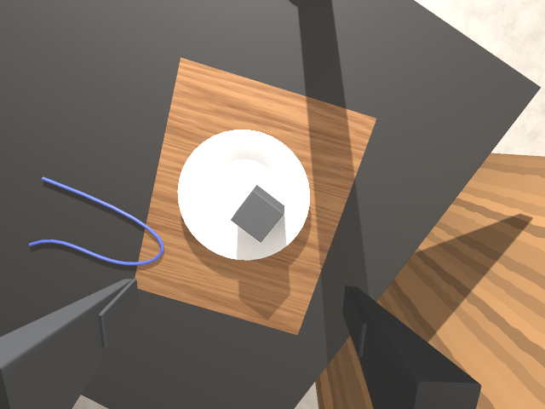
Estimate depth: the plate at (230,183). 458 millimetres.
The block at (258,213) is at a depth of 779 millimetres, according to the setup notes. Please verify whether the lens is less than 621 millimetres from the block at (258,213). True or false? False.
